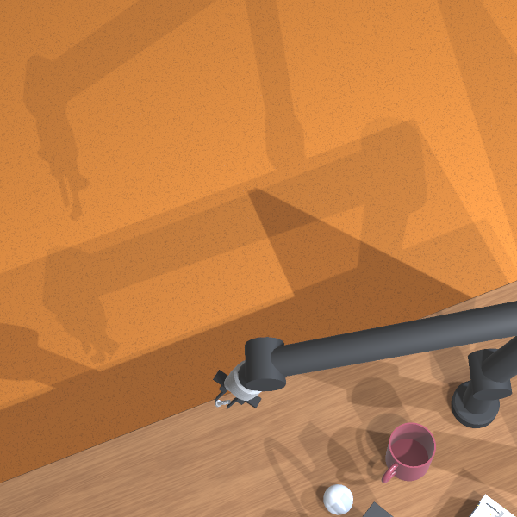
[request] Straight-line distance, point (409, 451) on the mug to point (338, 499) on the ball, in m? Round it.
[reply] ~0.2 m
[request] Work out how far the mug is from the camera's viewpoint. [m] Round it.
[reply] 1.8 m from the camera.
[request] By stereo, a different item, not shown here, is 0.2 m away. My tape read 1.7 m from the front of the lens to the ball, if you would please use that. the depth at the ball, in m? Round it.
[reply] The camera is 1.7 m from the ball.
